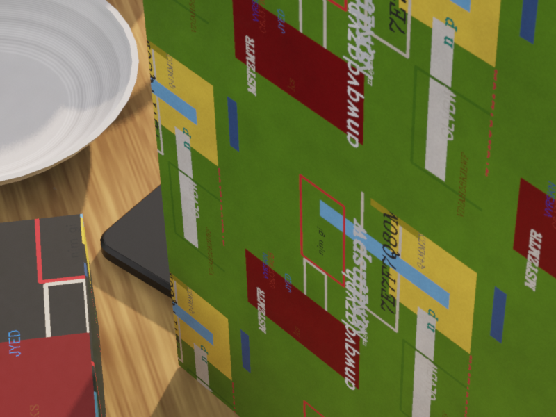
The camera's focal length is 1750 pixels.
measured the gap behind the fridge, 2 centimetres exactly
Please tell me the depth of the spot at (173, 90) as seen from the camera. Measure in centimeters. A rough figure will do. 61 centimetres
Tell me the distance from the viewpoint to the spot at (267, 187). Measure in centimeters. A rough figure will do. 59 centimetres
